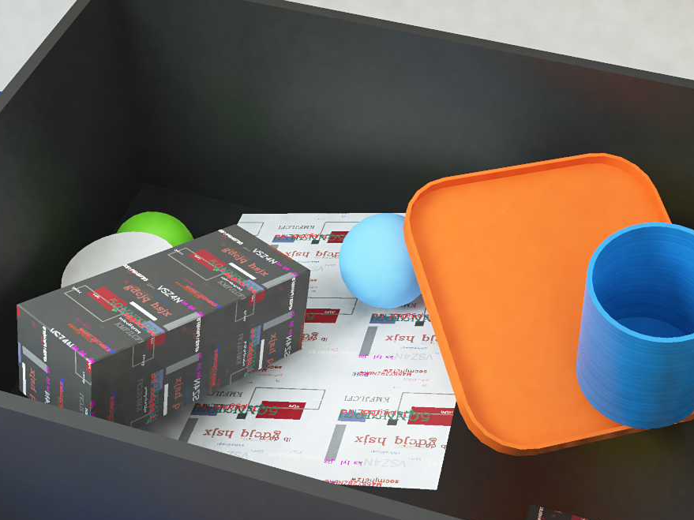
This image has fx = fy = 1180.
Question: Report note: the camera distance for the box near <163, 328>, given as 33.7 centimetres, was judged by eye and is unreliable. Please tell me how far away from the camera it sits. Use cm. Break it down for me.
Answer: Real span ~ 9.7 cm
Opposite edges: (139, 260), (191, 401)
Span in pixels = sqrt((191 - 139)**2 + (401 - 260)**2) = 150 px
Distance from the camera = focal length * real span / span in pixels = 1180 * 9.7 / 150 = 76.3 cm
